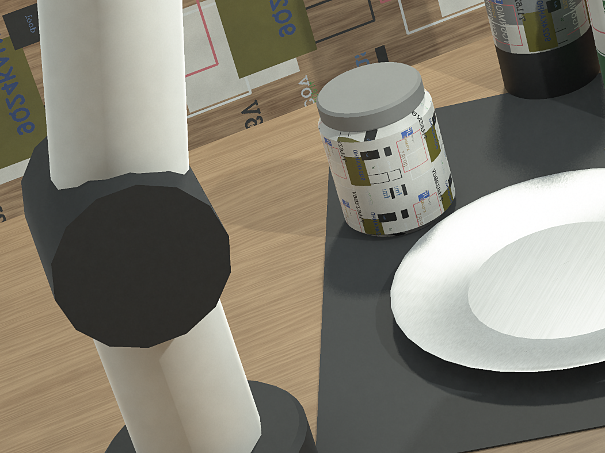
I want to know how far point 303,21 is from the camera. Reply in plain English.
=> The camera is 1.74 meters from point 303,21.
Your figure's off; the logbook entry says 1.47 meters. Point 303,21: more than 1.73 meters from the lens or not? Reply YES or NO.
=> NO
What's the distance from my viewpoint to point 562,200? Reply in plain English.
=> It's 1.14 meters away.
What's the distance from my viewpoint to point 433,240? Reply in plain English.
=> 1.13 meters.
